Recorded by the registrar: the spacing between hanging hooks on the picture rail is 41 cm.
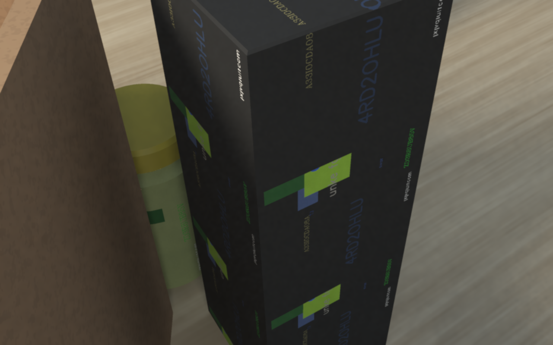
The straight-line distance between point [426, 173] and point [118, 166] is 25 cm.
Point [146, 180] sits 30 cm from the camera.
